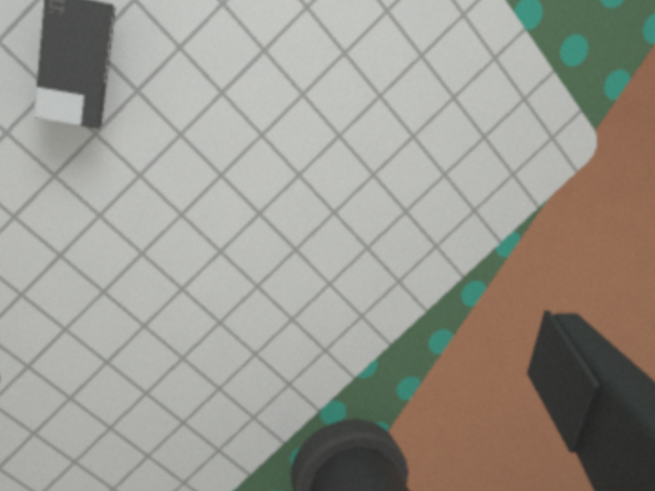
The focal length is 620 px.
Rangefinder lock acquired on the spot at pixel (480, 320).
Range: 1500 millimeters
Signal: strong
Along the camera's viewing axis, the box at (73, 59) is 308 millimeters out.
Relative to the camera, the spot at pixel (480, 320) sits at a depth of 1500 millimeters.
